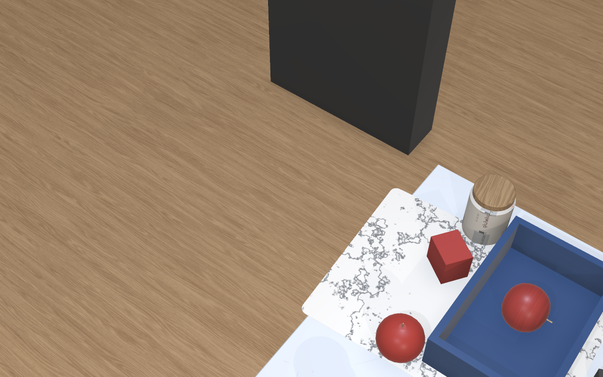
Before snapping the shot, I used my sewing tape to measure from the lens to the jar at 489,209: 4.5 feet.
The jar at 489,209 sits 4.5 feet from the camera.
